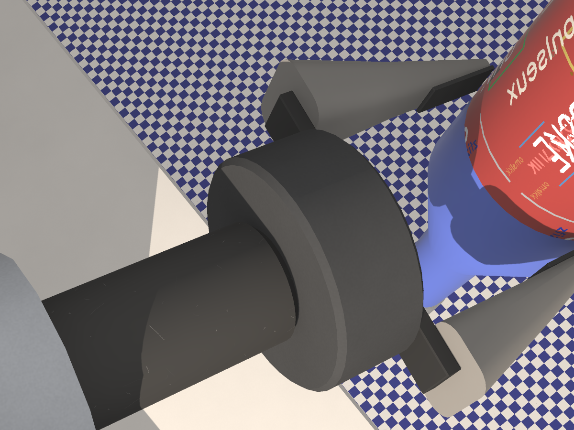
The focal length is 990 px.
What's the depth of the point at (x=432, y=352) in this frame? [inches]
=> 12.7 inches.
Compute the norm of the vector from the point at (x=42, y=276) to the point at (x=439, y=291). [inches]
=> 10.5 inches.
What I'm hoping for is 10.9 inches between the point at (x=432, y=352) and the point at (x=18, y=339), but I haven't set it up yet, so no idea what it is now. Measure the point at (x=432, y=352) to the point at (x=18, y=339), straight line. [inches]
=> 5.3 inches.
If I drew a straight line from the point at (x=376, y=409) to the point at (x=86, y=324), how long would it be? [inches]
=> 43.1 inches.
